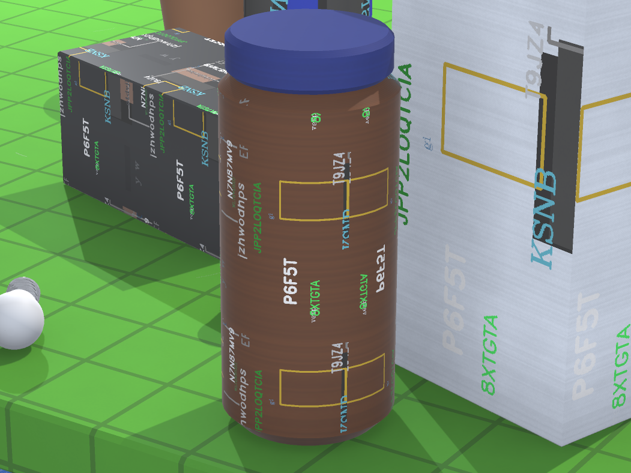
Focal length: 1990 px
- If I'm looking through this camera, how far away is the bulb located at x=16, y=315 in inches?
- 30.4 inches
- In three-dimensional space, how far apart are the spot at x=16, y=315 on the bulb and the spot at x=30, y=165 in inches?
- 8.9 inches
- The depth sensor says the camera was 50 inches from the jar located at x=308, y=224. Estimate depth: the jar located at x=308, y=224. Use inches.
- 50 inches
